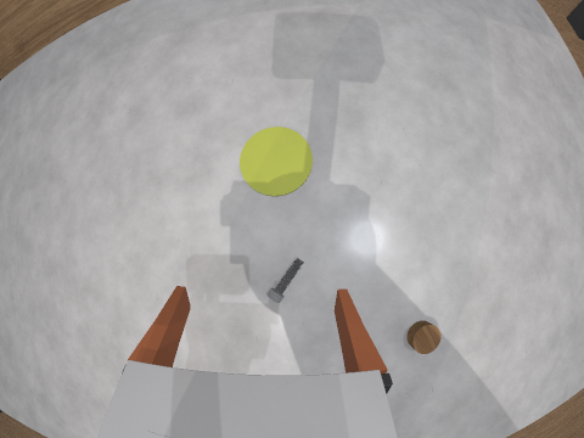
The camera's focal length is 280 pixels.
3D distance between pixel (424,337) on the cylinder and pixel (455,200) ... 18.3 cm
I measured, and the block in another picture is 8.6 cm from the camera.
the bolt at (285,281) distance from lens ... 31.7 cm
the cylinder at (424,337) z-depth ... 28.8 cm
